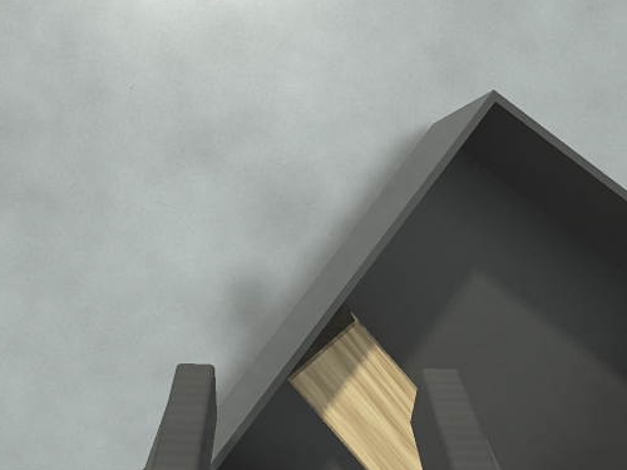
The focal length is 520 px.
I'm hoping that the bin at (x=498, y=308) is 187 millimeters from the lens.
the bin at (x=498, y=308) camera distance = 206 millimeters
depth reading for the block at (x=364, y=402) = 177 millimeters
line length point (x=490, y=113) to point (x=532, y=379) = 111 millimeters
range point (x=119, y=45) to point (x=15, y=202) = 74 millimeters
